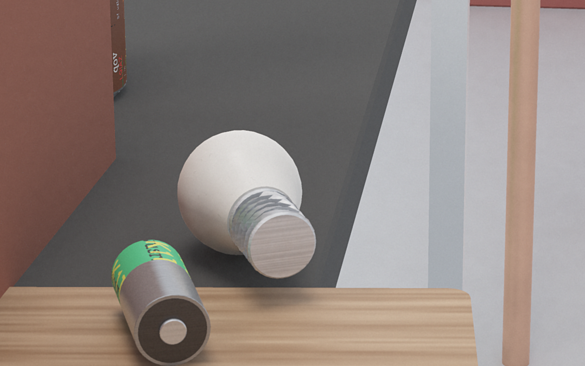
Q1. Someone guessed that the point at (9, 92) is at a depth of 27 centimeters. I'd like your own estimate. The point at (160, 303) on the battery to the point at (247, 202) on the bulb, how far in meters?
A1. 0.073

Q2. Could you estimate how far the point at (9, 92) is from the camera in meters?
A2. 0.817

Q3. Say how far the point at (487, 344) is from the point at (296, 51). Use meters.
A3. 1.318

